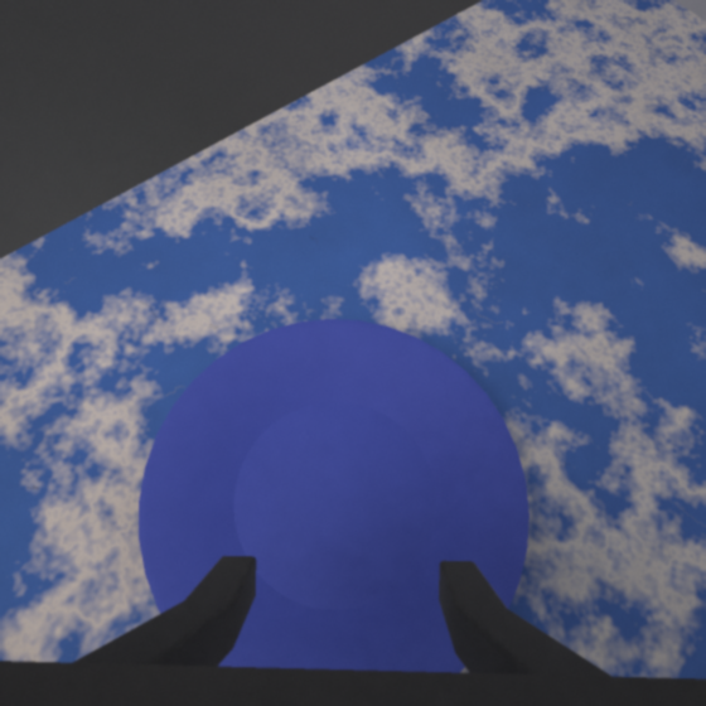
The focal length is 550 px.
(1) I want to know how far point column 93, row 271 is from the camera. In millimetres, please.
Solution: 273
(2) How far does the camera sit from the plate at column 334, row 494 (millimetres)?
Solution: 233
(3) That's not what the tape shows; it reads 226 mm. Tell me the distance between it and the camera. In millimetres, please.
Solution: 226
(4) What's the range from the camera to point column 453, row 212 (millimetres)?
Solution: 294
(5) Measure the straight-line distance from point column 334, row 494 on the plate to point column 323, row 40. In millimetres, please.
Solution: 1660
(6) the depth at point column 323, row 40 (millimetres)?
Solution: 1580
